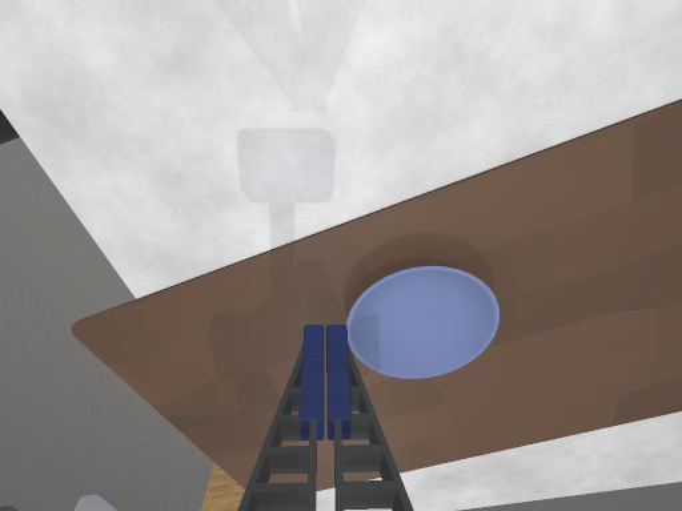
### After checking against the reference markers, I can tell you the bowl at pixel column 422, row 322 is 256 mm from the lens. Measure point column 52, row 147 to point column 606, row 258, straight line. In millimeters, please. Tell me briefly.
Straight line: 324 mm.

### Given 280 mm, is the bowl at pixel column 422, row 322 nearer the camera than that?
yes

